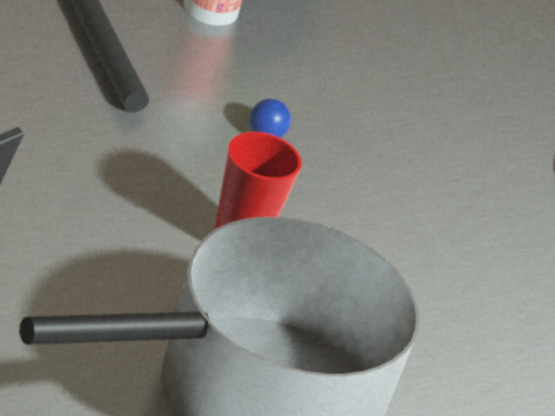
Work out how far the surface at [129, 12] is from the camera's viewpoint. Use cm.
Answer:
281
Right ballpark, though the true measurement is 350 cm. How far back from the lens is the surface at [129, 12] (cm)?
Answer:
350
